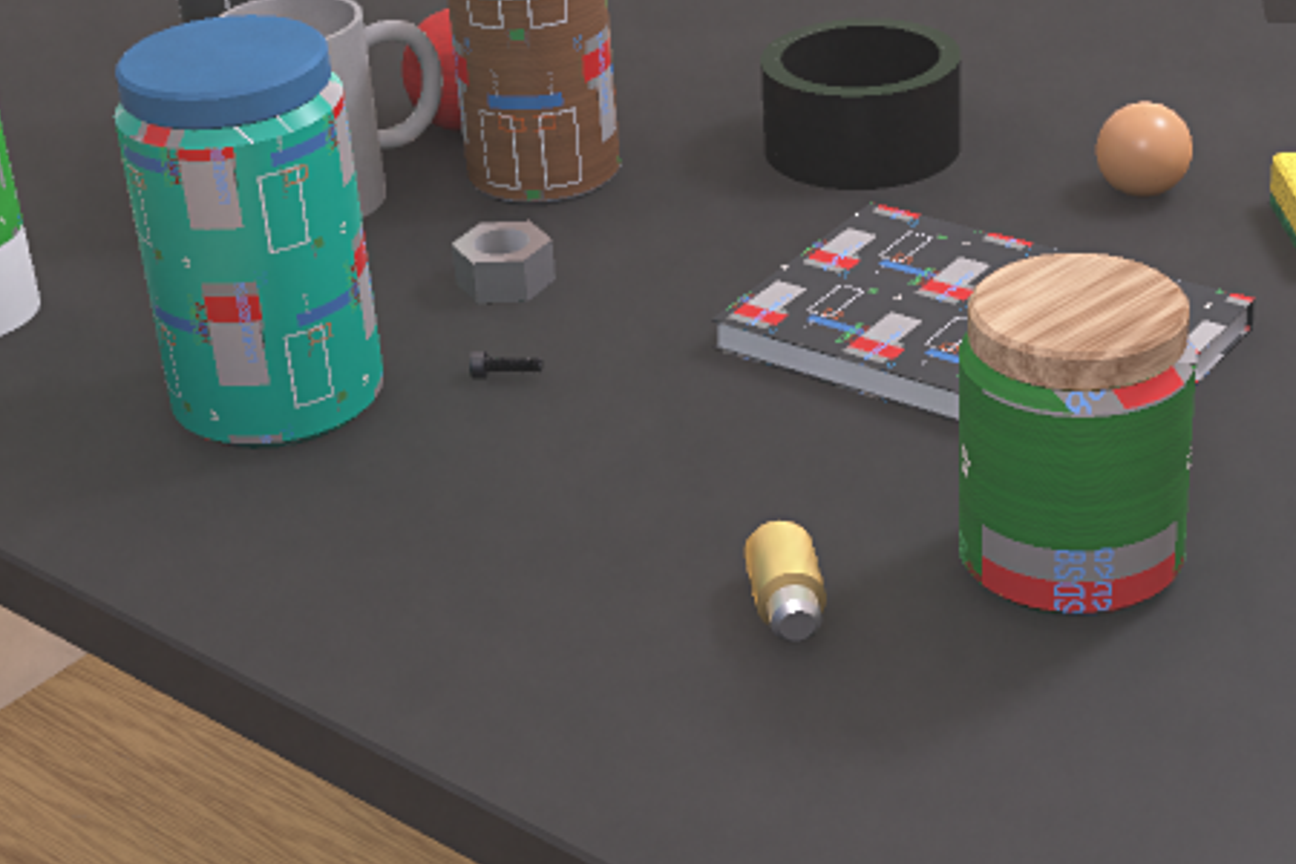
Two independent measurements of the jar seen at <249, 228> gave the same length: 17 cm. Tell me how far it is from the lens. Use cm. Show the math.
Real size = 17.0 cm (your figure)
Endpoints: (211, 18), (294, 442)
Size in pixels = √((294 - 211)² + (442 - 18)²) = 432 px
Focal length ≈ 2330 px
Depth = focal length × real size / size in pixels = 2330 × 17.0 / 432 = 91.7 cm
